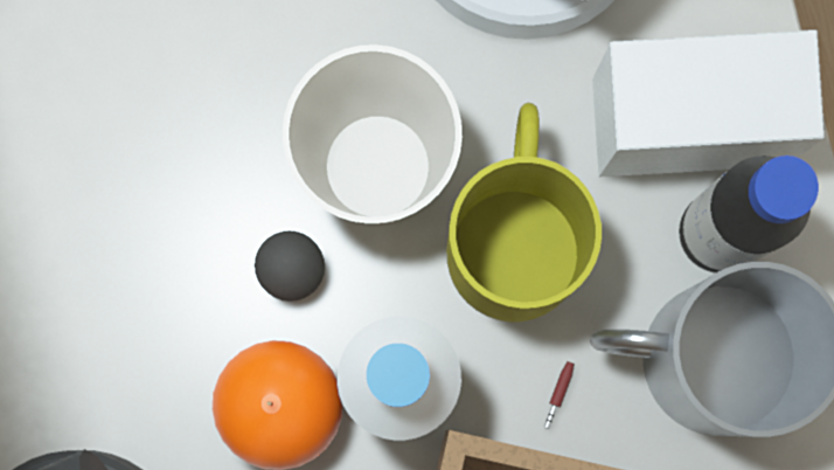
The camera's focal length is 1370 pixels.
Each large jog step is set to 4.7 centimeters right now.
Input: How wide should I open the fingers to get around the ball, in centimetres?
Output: 3.9
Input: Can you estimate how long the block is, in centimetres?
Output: 11.9
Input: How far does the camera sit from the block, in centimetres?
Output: 71.1
